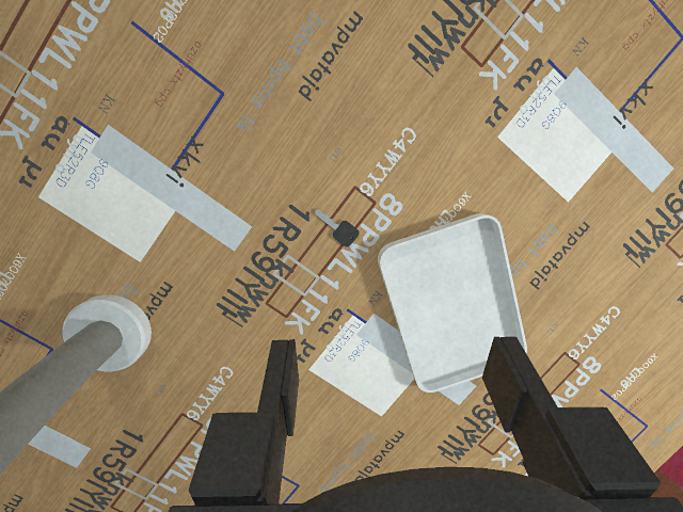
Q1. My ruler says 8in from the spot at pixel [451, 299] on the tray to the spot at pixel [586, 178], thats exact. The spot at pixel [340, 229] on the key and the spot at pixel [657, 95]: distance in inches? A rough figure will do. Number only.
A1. 15

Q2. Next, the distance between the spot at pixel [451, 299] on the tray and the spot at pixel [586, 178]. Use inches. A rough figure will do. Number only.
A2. 8

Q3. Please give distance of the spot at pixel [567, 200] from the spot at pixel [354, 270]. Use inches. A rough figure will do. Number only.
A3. 10

